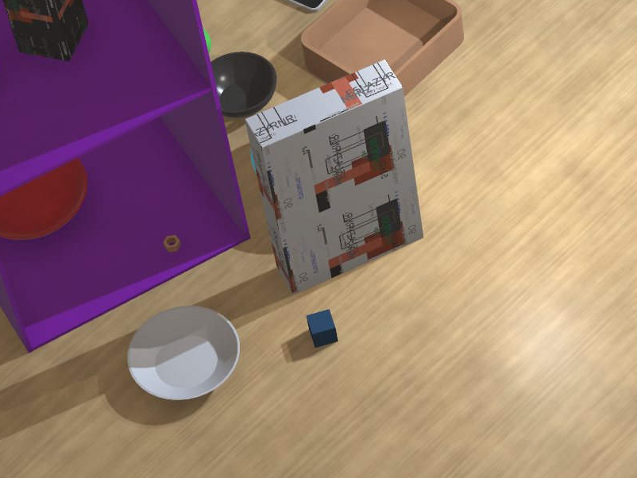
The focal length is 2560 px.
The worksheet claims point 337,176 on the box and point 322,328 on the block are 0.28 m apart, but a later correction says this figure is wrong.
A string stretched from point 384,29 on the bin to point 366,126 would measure 0.46 m.
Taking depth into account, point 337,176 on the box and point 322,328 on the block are 0.2 m apart.
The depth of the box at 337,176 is 3.12 m.
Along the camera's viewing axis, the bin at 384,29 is 3.51 m out.
